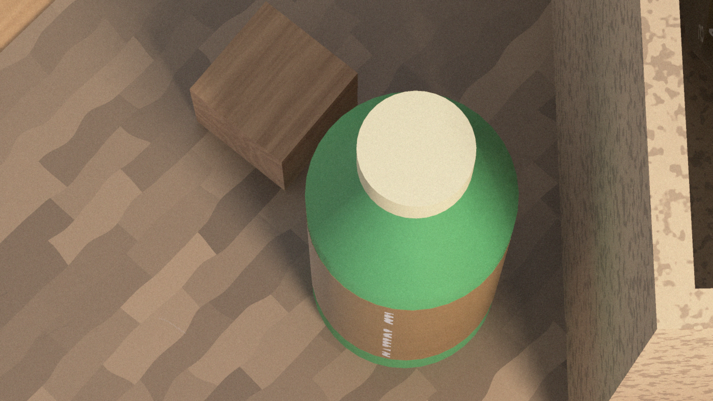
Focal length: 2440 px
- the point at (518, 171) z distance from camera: 77.4 cm
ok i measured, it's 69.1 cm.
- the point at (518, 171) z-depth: 69.1 cm
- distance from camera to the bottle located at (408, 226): 56 cm
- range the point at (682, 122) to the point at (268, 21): 20.1 cm
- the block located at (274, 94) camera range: 66.2 cm
